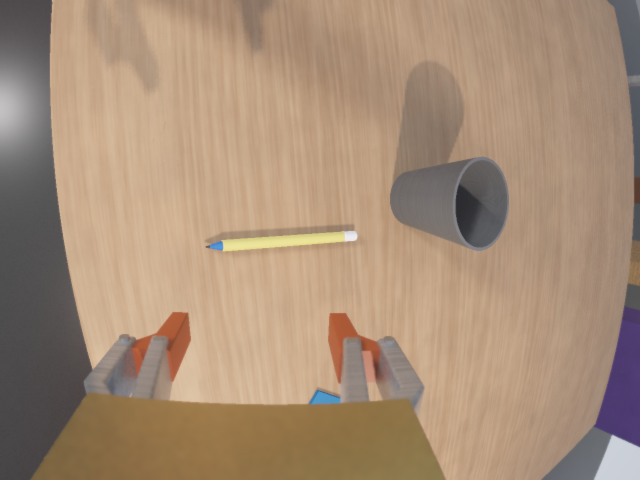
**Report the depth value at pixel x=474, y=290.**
19.2 in

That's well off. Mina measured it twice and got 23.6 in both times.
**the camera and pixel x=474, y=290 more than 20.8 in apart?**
Yep

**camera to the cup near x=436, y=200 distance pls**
15.8 in

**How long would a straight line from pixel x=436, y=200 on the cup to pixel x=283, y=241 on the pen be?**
6.7 in

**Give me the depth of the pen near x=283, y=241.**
16.3 in

